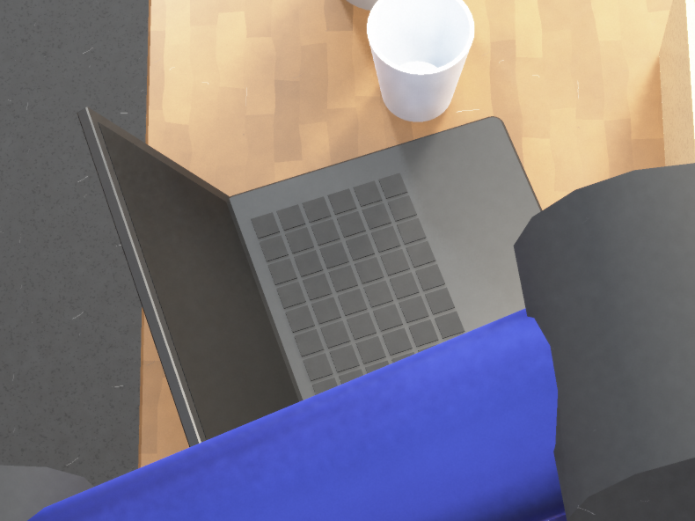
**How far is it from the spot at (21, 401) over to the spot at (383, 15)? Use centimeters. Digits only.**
81.1

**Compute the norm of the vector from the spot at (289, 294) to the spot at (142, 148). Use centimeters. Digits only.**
15.4

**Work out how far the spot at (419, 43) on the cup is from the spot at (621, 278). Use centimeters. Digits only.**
82.9

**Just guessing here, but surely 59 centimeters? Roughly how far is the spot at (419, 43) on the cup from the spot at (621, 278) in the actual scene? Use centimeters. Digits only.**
82.9

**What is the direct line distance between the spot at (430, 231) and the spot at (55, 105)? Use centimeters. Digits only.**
91.5

